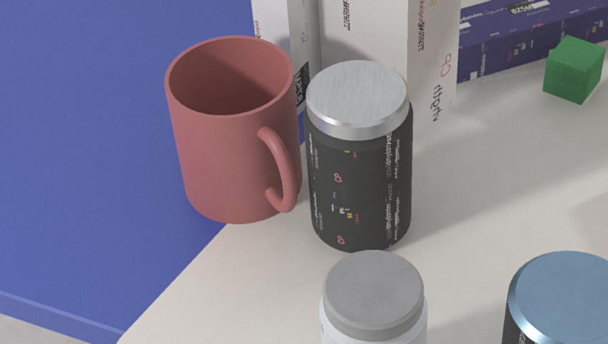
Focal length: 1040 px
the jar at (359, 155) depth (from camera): 66.8 centimeters.
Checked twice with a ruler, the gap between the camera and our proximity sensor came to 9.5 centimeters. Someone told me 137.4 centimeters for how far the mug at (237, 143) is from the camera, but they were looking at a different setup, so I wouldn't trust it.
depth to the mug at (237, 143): 71.5 centimeters.
